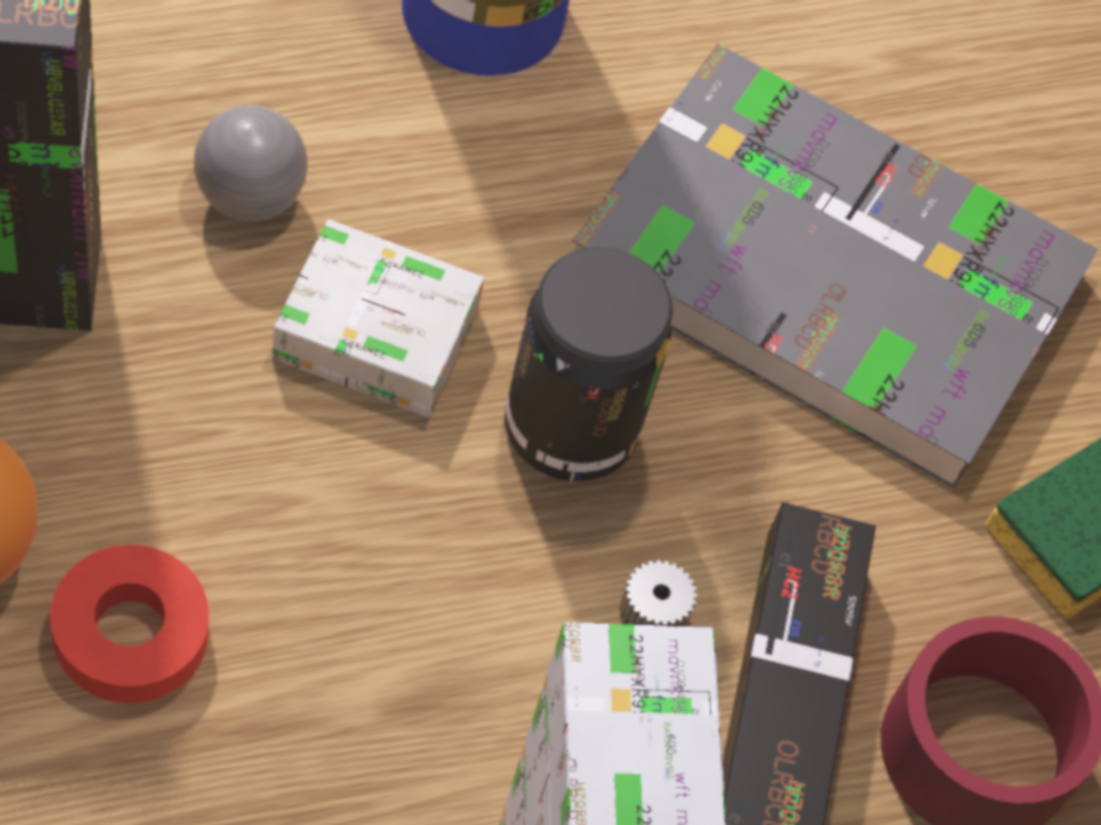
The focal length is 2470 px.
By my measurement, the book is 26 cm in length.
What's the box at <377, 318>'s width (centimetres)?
9.9 cm
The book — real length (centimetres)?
No need to estimate: it's 26 cm.
